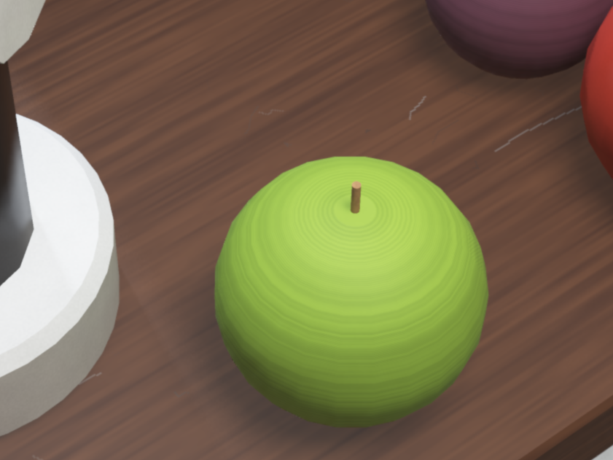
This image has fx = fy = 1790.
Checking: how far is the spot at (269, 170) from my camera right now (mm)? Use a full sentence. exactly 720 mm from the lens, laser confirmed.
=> Along the camera's viewing axis, the spot at (269, 170) is 720 mm out.
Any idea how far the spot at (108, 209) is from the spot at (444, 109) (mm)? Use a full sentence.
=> Taking depth into account, the spot at (108, 209) and the spot at (444, 109) are 162 mm apart.
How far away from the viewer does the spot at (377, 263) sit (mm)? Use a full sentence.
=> Relative to the camera, the spot at (377, 263) sits at a depth of 583 mm.
